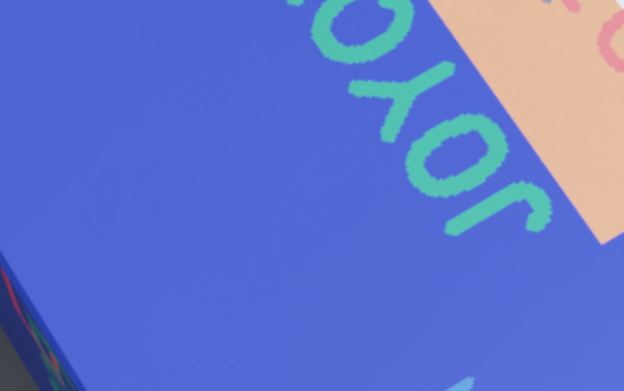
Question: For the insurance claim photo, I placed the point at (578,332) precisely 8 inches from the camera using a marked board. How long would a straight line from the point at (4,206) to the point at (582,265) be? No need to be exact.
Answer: I get 2 inches.

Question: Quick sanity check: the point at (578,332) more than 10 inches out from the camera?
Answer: No.

